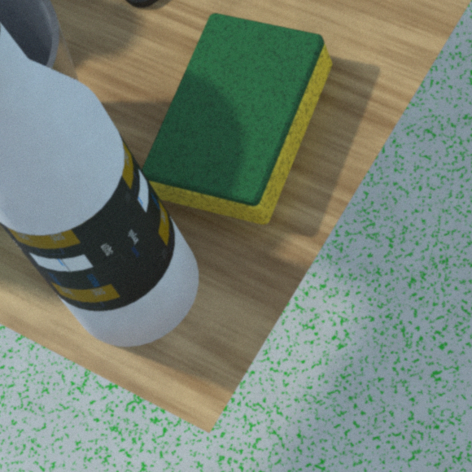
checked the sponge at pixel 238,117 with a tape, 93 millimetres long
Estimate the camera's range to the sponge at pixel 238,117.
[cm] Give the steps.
Physical size = 9.3 cm (given)
Endpoints: (200, 208), (274, 25)
Size in pixels = √((274 − 200)² + (208 − 25)²) = 197 px
Focal length ≈ 1760 px
Distance from the camera = focal length × physical size / size in pixels = 1760 × 9.3 / 197 = 83.1 cm
